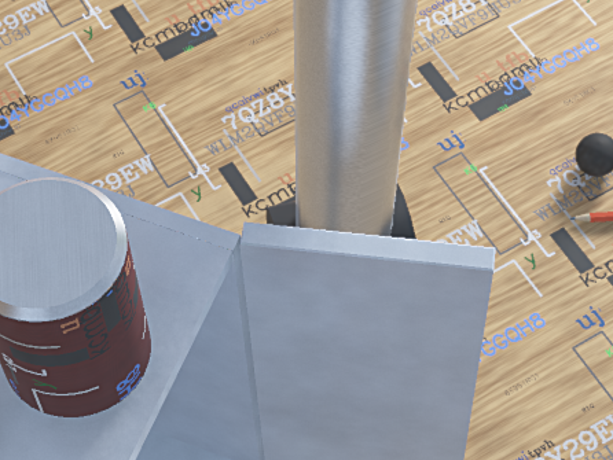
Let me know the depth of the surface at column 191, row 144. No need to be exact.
approximately 63 inches
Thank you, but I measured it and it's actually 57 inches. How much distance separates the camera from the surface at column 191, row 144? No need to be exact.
57 inches
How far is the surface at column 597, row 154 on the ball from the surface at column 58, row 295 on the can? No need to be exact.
approximately 33 inches
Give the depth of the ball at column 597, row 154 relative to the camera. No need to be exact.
approximately 55 inches
